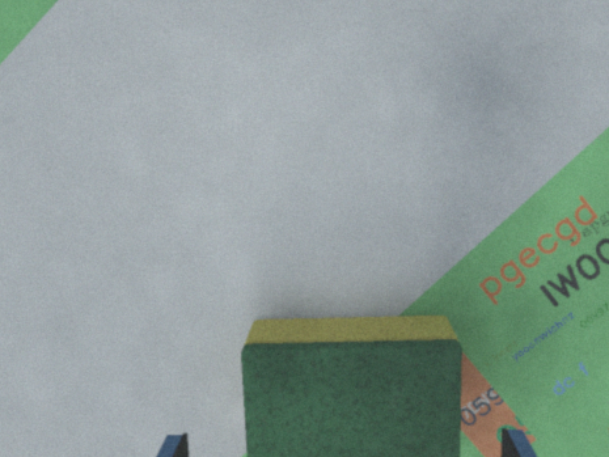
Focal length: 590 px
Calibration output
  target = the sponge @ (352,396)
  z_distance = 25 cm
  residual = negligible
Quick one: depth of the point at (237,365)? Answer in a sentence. The point at (237,365) is at a depth of 28.9 cm.
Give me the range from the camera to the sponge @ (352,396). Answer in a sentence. Along the camera's viewing axis, the sponge @ (352,396) is 25 cm out.
